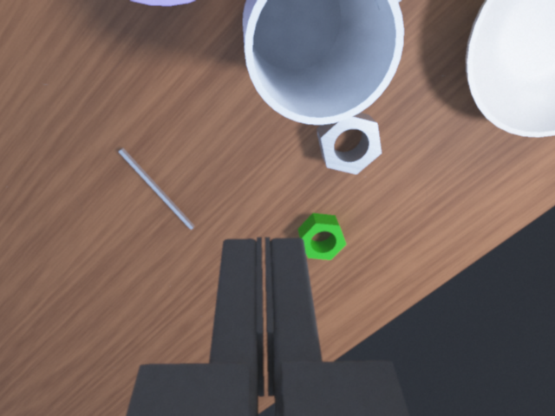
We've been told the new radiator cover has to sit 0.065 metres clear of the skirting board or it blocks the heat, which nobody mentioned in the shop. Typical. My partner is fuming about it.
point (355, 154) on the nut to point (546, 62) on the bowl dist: 0.139 metres
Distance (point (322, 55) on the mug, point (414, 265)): 0.197 metres
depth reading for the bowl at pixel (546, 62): 0.299 metres
